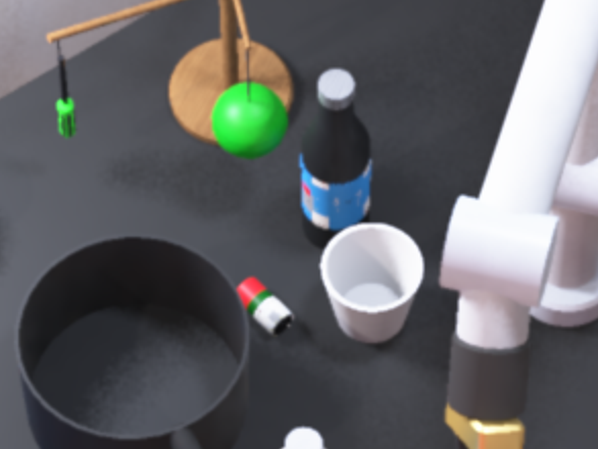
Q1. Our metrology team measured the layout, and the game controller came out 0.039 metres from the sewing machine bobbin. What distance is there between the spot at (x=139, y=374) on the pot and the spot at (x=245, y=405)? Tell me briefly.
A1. Approximately 0.1 metres.

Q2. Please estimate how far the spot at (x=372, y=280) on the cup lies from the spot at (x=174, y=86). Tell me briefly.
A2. Around 0.27 metres.

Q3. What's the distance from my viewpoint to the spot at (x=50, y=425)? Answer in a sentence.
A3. The spot at (x=50, y=425) sits about 3.71 metres away.

